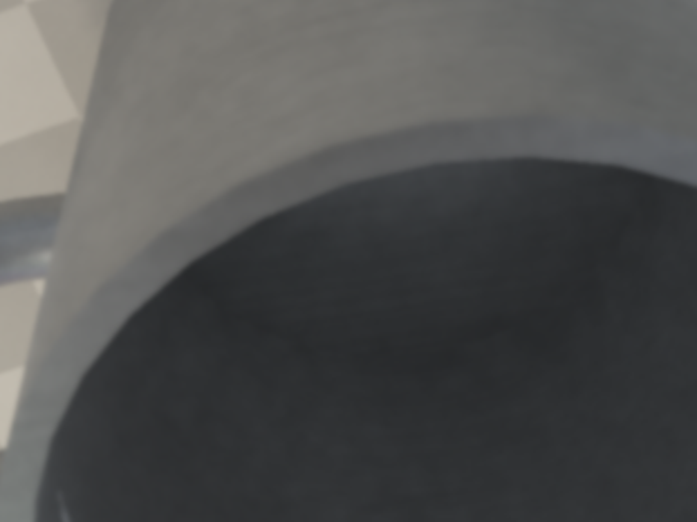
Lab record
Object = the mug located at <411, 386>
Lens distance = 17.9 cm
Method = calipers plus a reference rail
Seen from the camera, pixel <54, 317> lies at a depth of 9.8 cm.
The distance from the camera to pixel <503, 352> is 18 cm.
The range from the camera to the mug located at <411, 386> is 17.9 cm.
